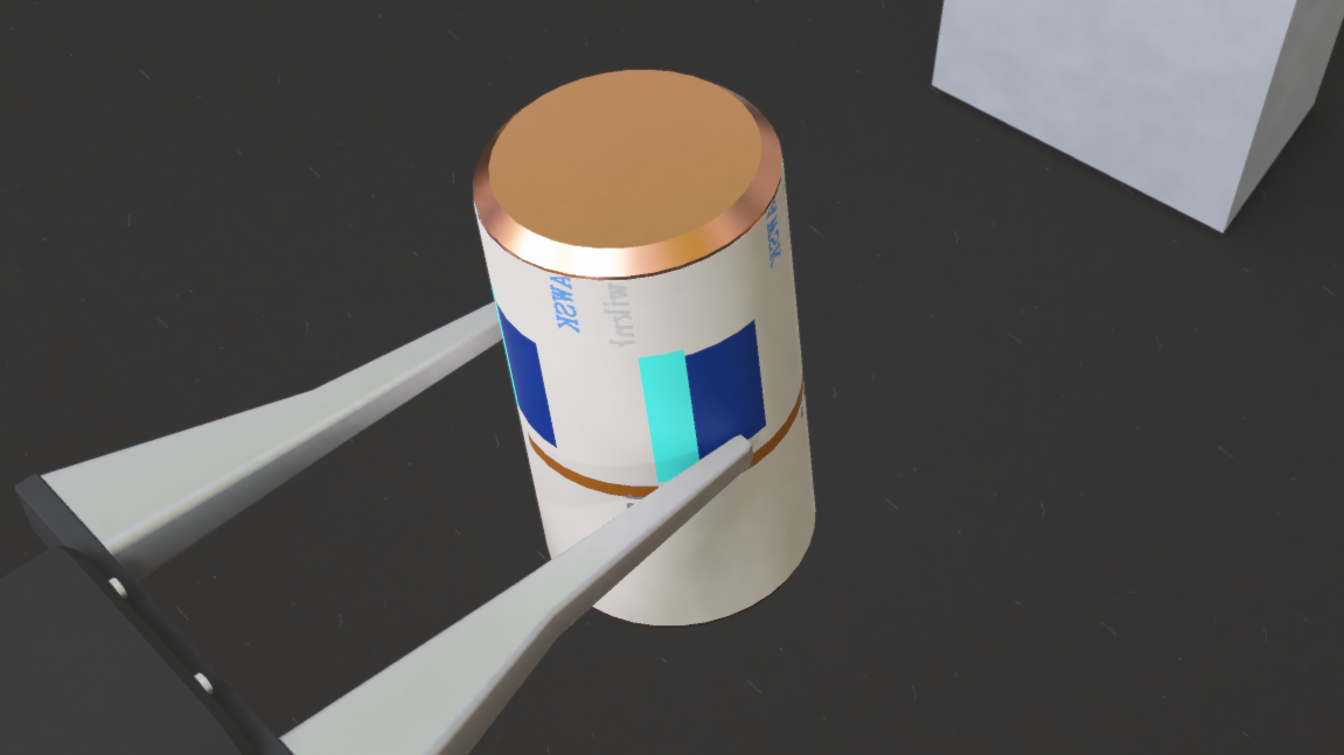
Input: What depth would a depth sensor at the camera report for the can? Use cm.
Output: 49.3
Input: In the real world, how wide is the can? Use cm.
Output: 6.3
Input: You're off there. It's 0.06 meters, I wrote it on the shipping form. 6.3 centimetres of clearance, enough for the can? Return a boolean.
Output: True
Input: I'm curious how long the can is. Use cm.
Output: 12.5
